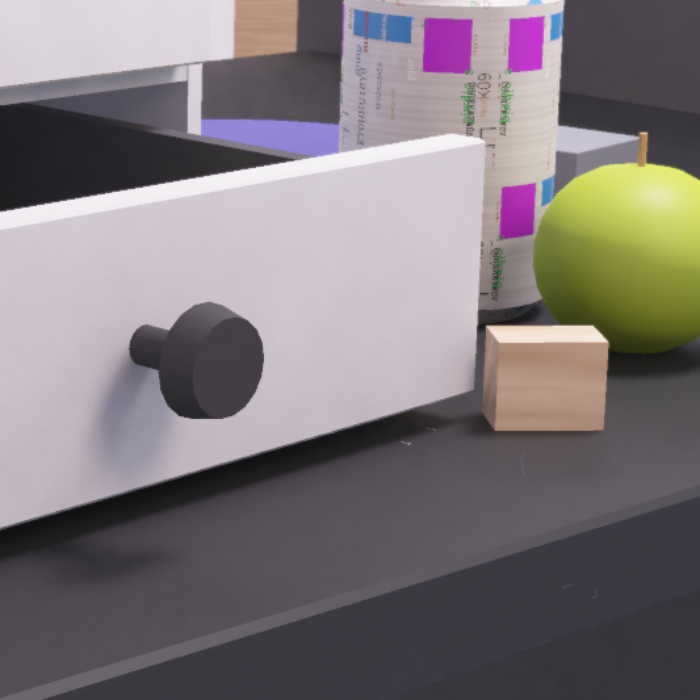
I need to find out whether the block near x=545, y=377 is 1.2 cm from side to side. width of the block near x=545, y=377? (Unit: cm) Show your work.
Distance from the camera ≈ 67.2 cm
Endpoints: (483, 378), (606, 378)
Apparent size = 606 - 483 = 123 px
Focal length ≈ 2440 px
Physical size = distance from the camera * apparent size / focal length = 67.2 * 123 / 2440 = 3.4 cm
